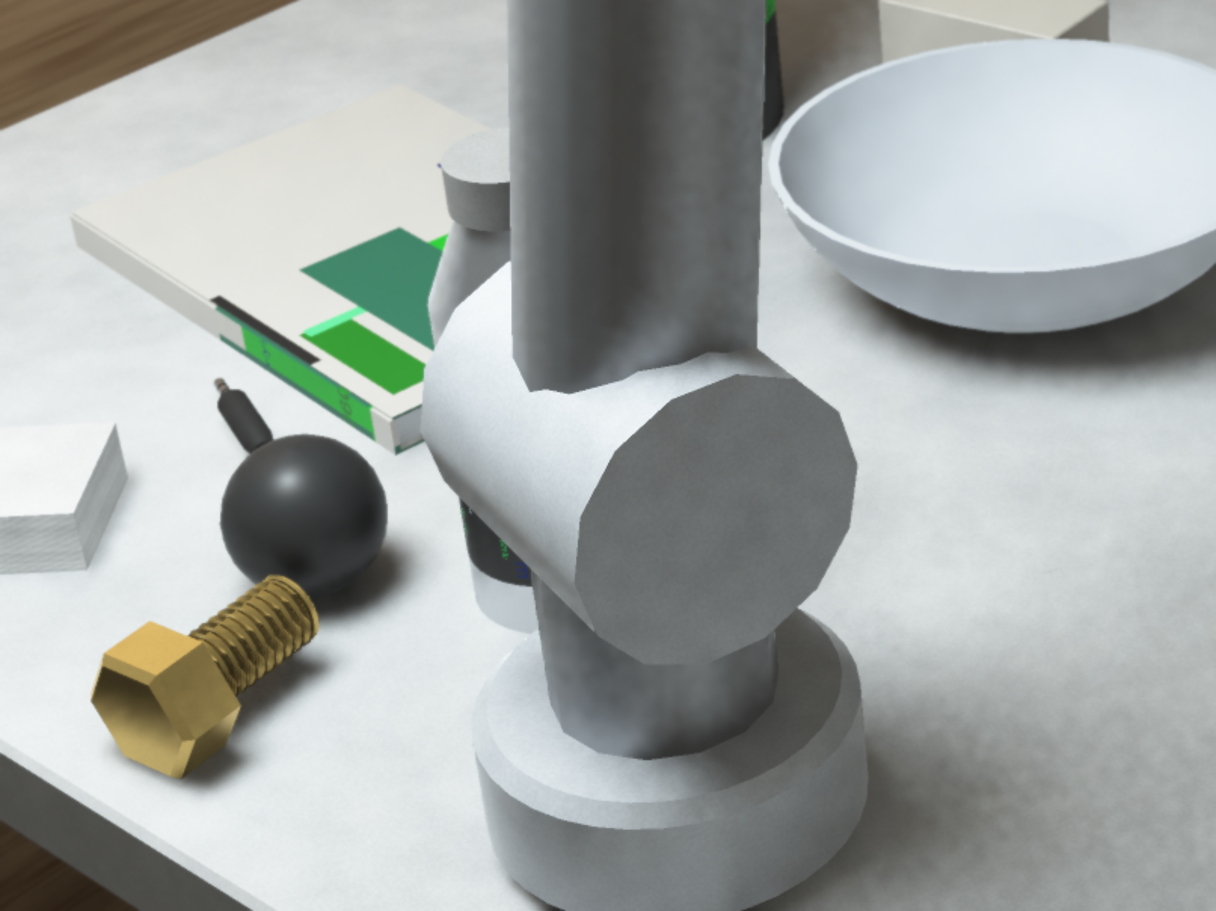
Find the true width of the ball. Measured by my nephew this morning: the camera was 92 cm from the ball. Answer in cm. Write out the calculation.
Depth ≈ 92.0 cm, as given
Endpoints: (223, 493), (385, 534)
Size in pixels = √((385 - 223)² + (534 - 493)²) = 167 px
Focal length ≈ 2810 px
Real size = depth · size in pixels / focal length = 92.0 · 167 / 2810 = 5.5 cm
